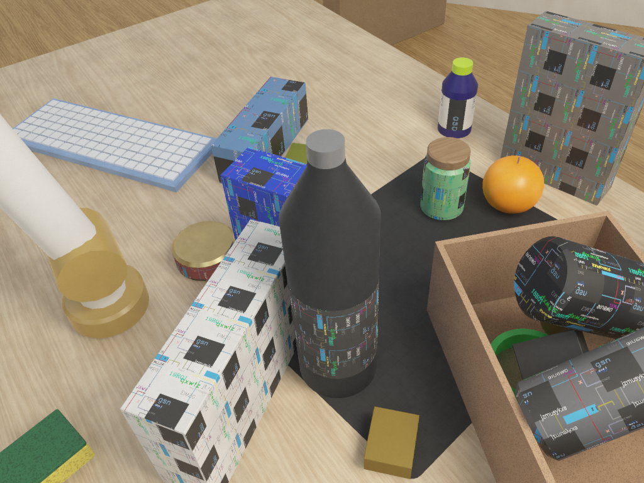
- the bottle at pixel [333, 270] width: 8.3 centimeters
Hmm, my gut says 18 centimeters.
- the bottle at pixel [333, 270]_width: 8.3 centimeters
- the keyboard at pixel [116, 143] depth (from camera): 97.2 centimeters
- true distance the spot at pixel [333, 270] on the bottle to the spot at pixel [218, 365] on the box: 12.9 centimeters
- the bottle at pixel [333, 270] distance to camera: 49.6 centimeters
